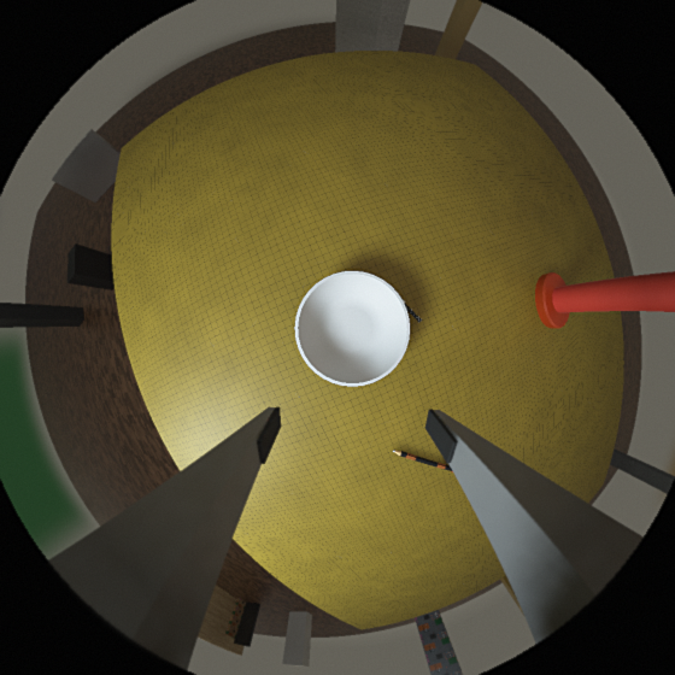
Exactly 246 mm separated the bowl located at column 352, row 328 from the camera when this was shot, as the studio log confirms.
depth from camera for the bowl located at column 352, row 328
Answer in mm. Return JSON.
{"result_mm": 246}
